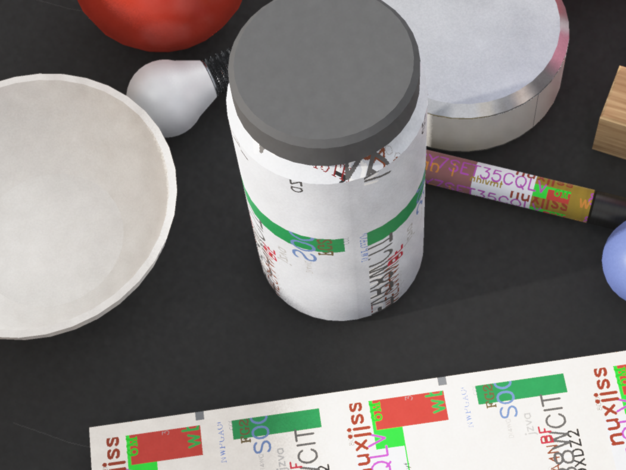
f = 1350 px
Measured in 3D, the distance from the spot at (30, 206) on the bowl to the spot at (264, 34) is 17 cm.
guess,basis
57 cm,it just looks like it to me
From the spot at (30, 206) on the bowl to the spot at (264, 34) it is 17 cm.
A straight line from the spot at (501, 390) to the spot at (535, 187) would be 9 cm long.
